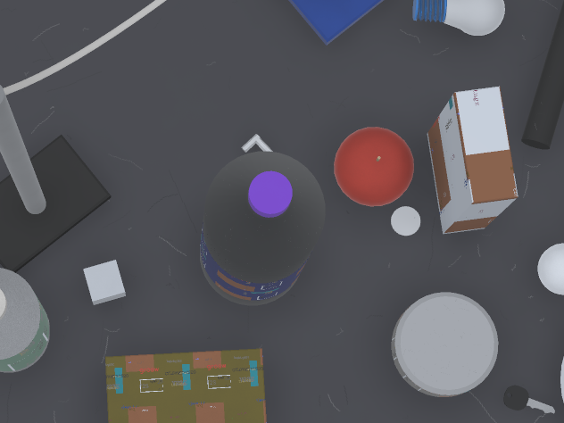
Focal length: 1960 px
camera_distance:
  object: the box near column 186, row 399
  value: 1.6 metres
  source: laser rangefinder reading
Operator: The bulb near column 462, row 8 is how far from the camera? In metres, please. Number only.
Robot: 1.71
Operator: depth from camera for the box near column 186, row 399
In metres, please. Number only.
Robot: 1.6
